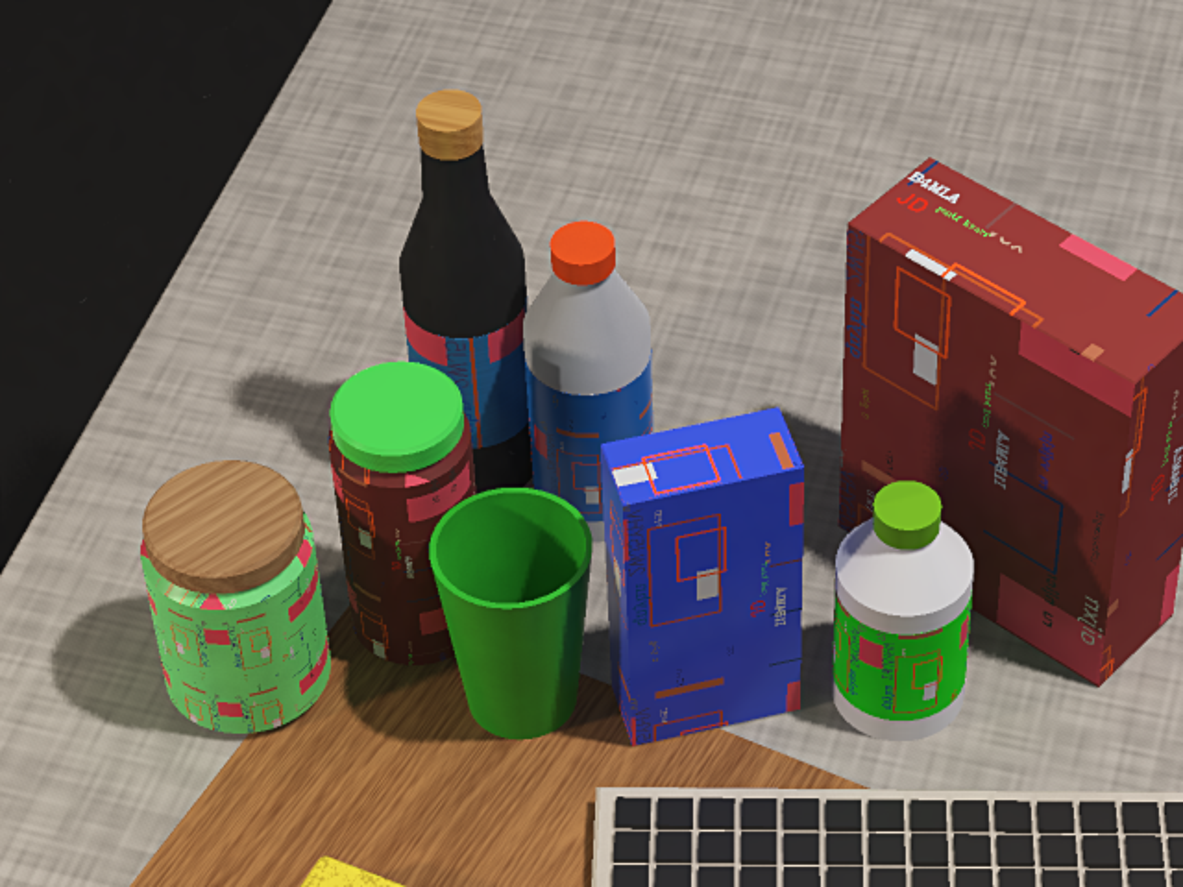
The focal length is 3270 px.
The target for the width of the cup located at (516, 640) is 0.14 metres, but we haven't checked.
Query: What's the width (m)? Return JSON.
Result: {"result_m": 0.06}
